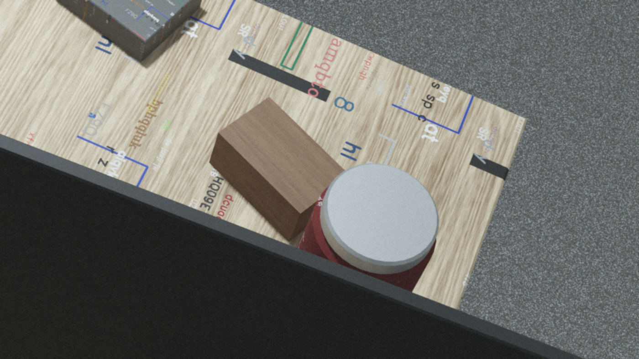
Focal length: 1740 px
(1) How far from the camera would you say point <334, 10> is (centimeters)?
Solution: 250.5 cm.
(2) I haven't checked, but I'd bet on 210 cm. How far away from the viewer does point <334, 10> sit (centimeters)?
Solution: 250.5 cm.
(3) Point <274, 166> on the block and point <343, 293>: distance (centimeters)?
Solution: 49.4 cm.
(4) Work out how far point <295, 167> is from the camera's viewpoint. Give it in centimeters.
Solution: 125.1 cm.
